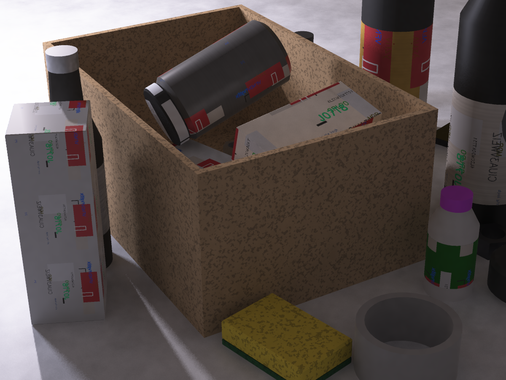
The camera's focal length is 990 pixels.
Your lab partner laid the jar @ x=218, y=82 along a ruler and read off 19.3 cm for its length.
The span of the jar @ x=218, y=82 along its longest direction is 19.3 cm.
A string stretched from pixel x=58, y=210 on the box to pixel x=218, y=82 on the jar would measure 28.7 cm.
